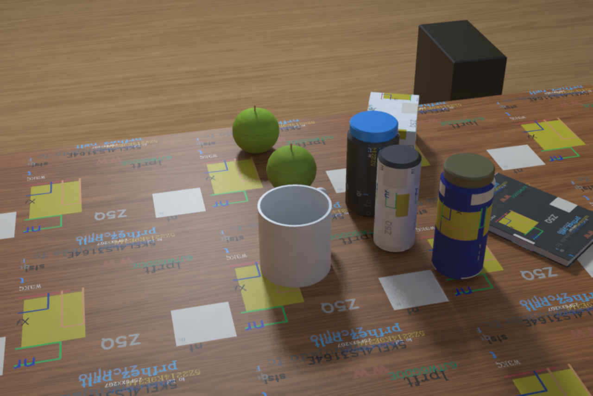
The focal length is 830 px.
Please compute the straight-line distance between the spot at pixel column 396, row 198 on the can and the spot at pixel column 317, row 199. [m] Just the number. 0.098
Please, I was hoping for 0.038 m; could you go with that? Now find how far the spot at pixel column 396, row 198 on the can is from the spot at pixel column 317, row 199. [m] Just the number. 0.098
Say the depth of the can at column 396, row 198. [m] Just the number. 1.01
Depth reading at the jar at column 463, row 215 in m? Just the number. 0.957
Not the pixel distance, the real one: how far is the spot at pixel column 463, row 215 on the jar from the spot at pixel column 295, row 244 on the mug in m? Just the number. 0.197
